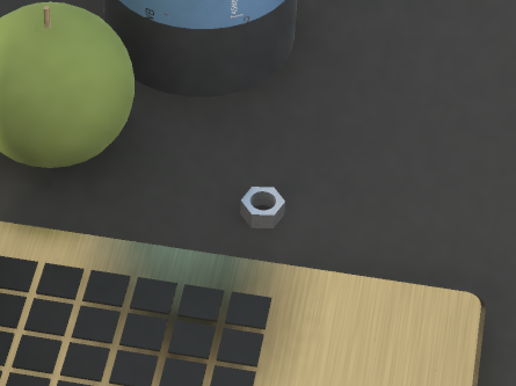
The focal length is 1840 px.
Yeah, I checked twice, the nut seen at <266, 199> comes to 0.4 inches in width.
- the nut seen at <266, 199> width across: 0.4 inches
